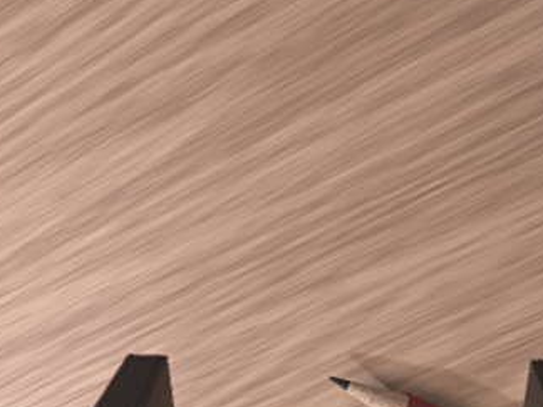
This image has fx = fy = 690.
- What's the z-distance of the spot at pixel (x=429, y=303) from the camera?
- roughly 302 mm
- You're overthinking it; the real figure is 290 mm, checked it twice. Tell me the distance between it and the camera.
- 290 mm
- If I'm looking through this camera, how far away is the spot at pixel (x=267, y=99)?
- roughly 268 mm
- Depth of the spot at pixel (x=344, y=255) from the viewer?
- roughly 287 mm
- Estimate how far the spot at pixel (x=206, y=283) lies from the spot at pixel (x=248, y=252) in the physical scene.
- roughly 25 mm
